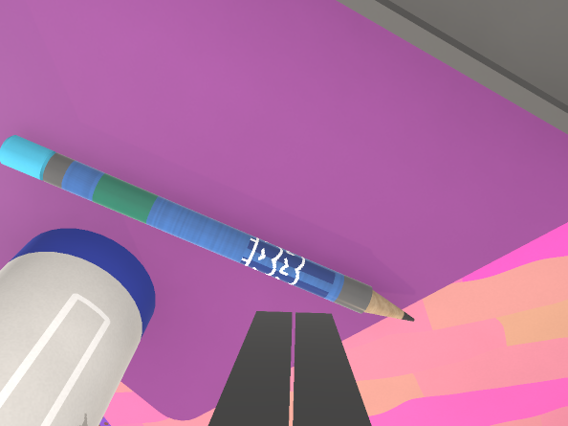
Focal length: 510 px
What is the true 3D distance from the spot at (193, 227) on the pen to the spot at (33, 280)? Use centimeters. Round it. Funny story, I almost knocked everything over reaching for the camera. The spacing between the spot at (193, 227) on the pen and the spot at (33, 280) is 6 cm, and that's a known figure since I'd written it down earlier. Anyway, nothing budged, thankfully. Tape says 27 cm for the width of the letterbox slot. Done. 6 cm
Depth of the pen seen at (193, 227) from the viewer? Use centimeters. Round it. 20 cm
